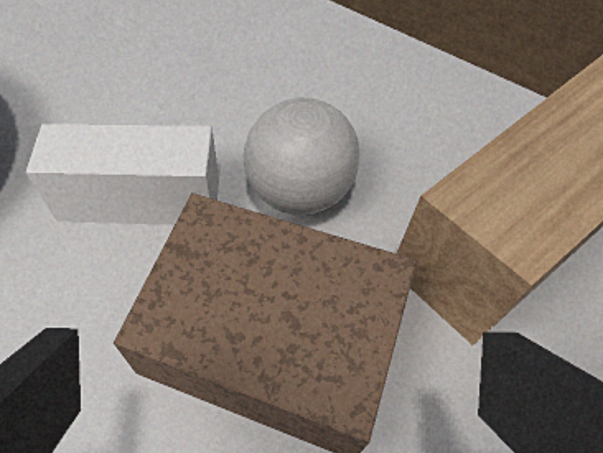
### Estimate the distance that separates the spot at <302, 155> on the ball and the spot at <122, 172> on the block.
3.2 in

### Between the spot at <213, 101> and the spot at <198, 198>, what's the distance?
4.3 in

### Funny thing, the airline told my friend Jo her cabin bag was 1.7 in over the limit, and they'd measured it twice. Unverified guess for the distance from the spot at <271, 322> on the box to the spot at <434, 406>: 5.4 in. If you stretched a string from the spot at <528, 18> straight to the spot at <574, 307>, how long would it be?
64.7 in

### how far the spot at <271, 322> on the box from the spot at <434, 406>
3.3 in

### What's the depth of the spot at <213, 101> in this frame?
12.7 in

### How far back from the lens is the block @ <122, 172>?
9.4 in

